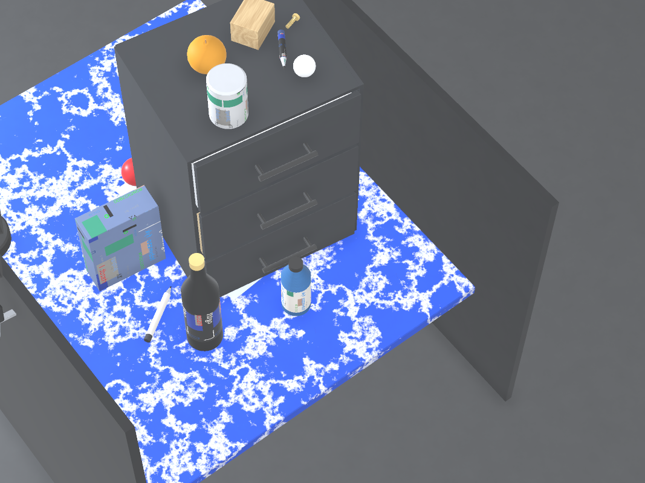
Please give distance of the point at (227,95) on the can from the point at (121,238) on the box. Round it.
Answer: 0.5 metres
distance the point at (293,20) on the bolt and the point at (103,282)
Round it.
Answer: 0.7 metres
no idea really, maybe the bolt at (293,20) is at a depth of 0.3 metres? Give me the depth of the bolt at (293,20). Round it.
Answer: 3.1 metres
